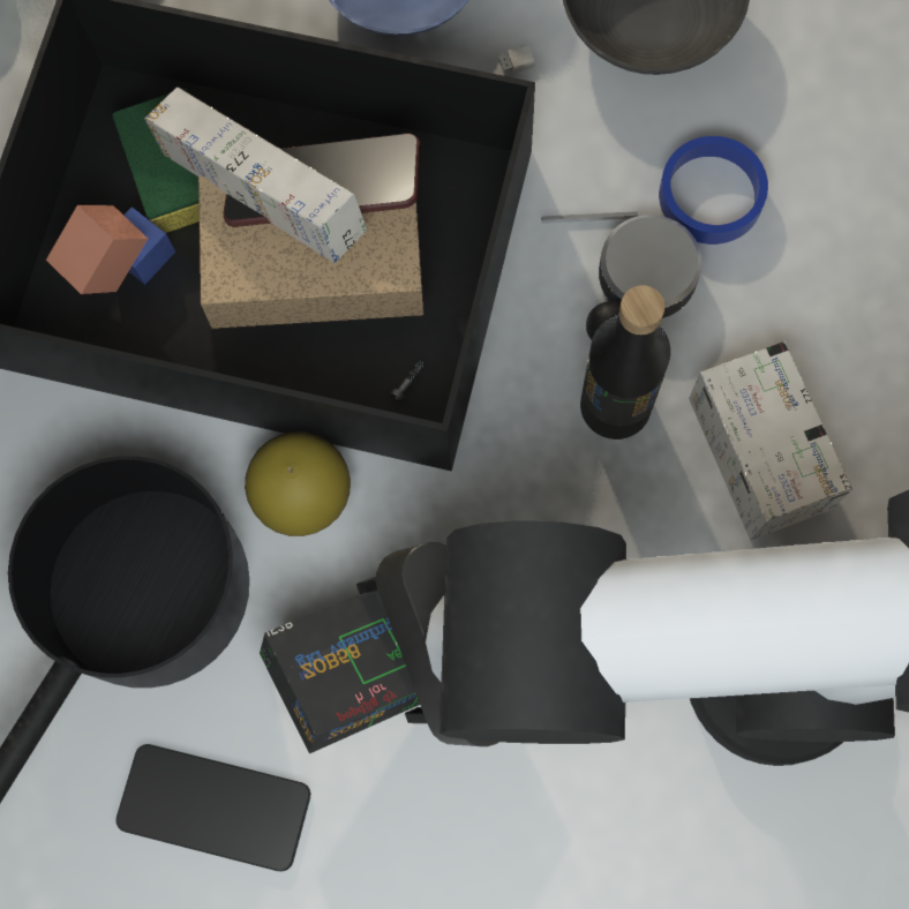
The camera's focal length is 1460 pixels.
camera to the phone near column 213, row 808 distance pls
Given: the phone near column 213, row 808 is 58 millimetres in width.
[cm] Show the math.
Physical size = 5.8 cm (from the question)
Endpoints: (202, 852), (224, 762)
Size in pixels = sqrt((224 - 202)^2 + (852 - 762)^2) = 93 px
Depth = focal length * physical size / size in pixels = 1460 * 5.8 / 93 = 91.1 cm
